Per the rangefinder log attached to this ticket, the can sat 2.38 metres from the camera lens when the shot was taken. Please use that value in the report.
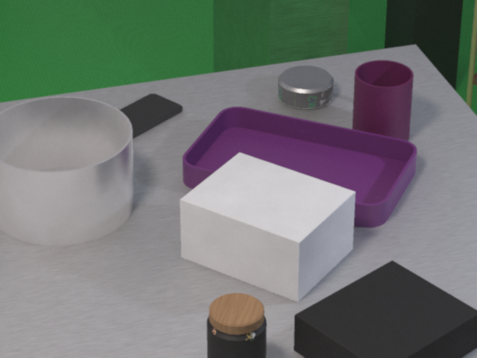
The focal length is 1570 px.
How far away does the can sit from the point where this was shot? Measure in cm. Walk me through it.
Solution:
Depth ~ 238.0 cm (from the question)
No estimate is needed, so the answer is 238.0 cm.
